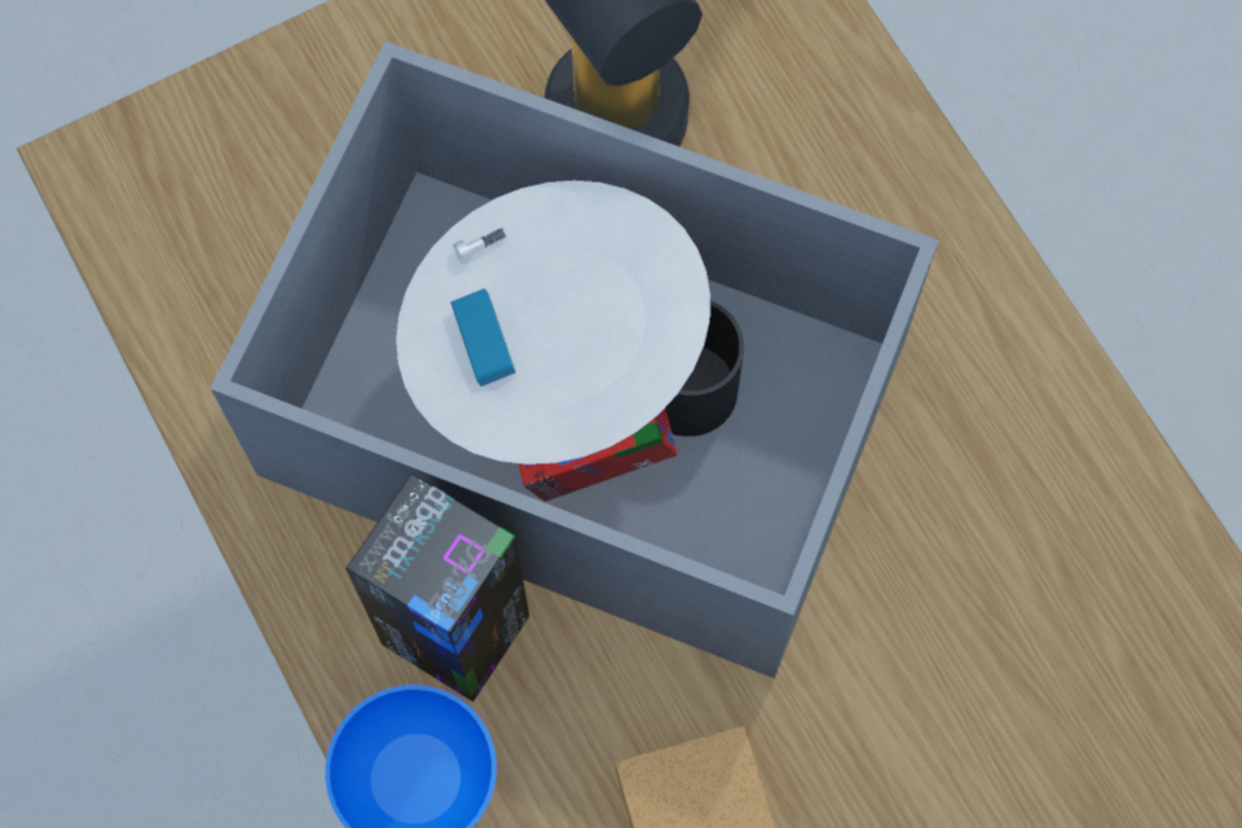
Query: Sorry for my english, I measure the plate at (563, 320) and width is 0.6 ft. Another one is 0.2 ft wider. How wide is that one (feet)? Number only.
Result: 0.8
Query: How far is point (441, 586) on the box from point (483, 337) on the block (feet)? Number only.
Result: 0.6
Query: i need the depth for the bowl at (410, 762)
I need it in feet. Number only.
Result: 4.1
